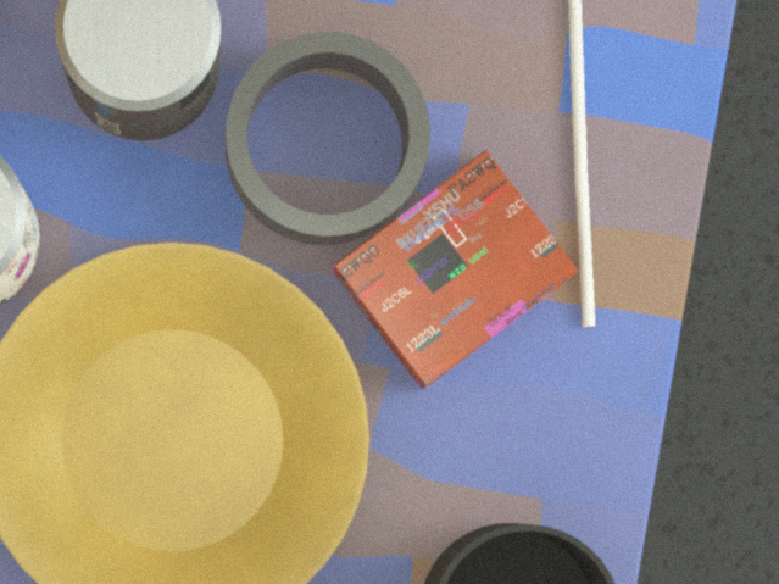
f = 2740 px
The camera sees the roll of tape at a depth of 1.29 metres.
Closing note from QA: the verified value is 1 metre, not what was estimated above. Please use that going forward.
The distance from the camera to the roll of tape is 1 metre.
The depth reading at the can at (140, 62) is 0.94 metres.
